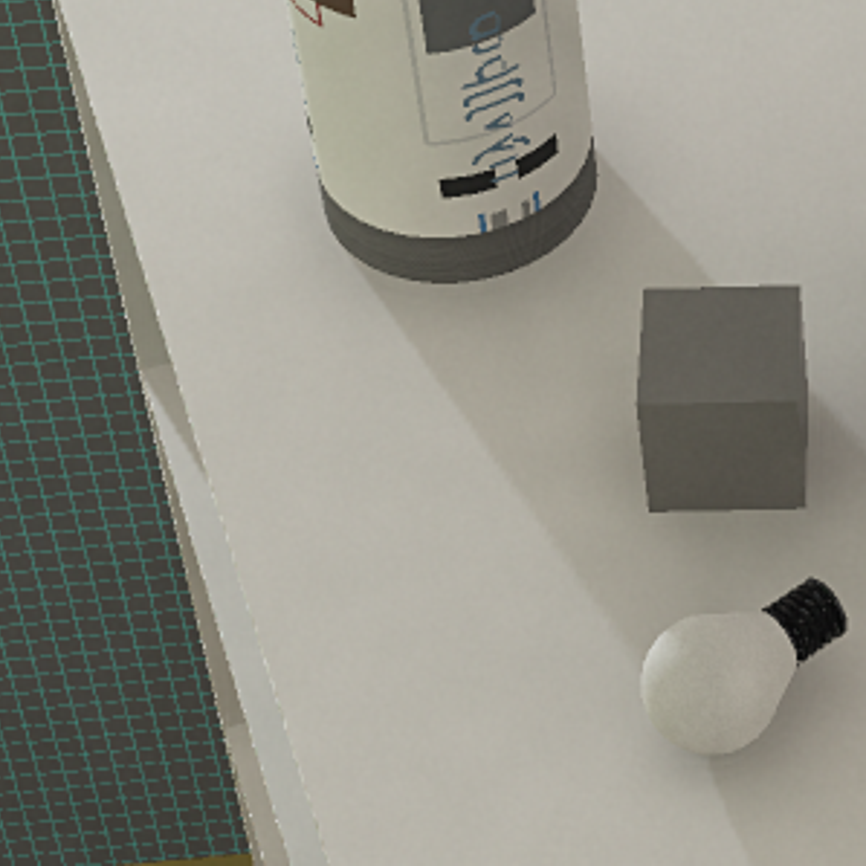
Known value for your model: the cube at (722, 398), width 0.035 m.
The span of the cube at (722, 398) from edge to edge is 0.035 m.
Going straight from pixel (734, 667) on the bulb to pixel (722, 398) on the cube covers 0.065 m.
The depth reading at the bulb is 0.802 m.
